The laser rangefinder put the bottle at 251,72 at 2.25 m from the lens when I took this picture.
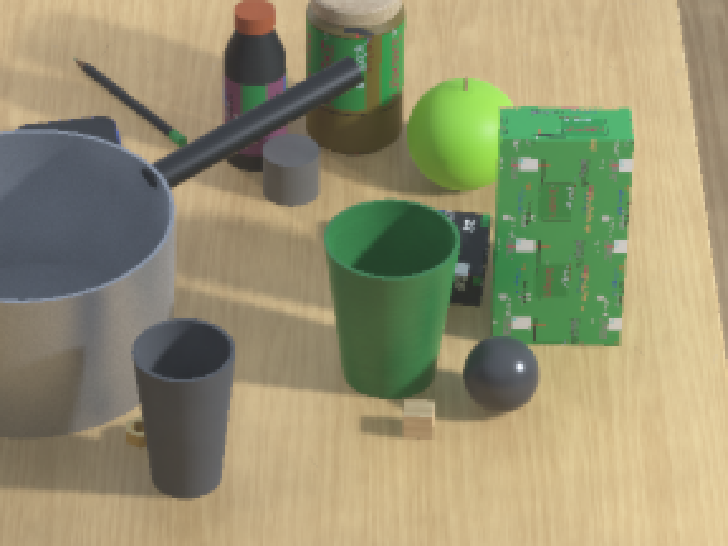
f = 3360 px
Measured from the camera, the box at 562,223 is 2.09 m away.
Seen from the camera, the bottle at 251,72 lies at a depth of 2.25 m.
